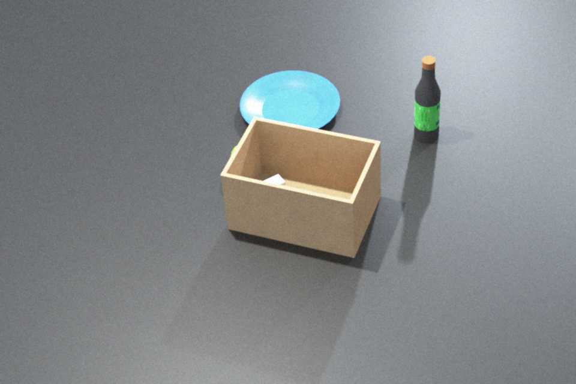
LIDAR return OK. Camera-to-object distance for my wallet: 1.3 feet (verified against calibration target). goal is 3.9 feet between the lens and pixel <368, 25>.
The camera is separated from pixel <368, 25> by 10.1 feet.
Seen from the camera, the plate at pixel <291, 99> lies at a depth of 9.4 feet.
